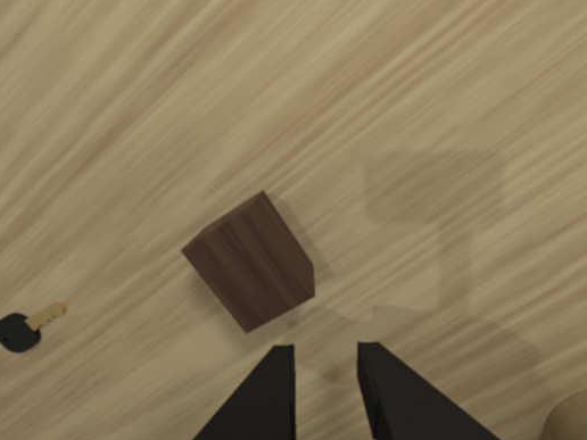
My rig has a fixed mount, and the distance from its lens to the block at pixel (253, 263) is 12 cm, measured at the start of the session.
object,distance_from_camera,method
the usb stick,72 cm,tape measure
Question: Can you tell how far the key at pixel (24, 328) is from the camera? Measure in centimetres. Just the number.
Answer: 17

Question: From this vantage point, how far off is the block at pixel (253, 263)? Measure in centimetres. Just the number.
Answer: 12

